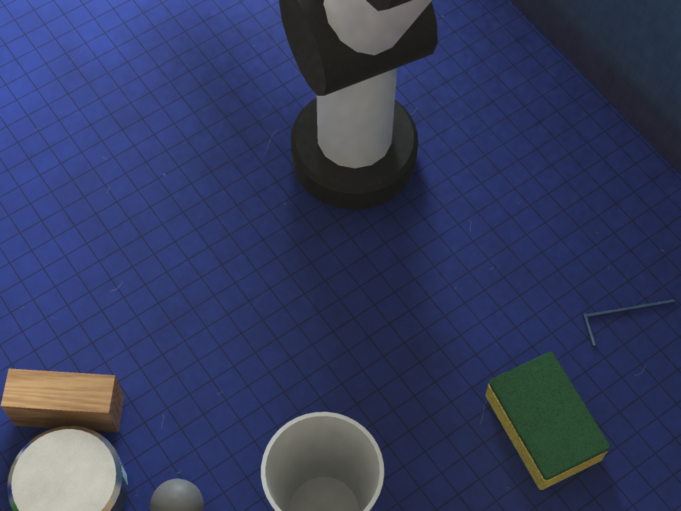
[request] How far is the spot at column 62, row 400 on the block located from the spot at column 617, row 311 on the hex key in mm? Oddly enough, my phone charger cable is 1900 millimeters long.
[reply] approx 451 millimeters
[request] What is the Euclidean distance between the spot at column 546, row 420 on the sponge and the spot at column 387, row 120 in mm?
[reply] ~271 millimeters
